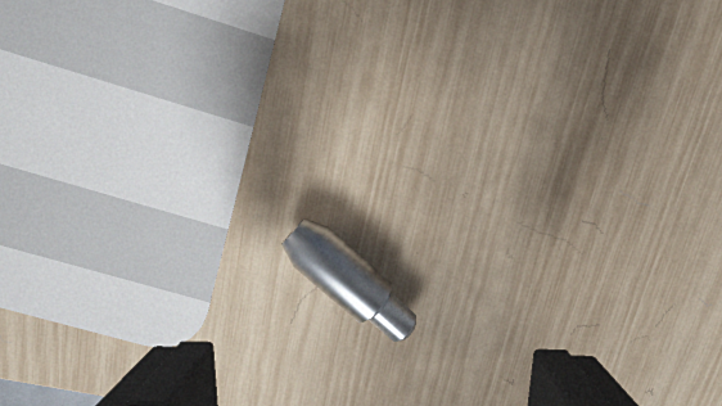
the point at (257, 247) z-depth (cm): 13.1
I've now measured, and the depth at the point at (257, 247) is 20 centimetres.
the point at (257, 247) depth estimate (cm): 20
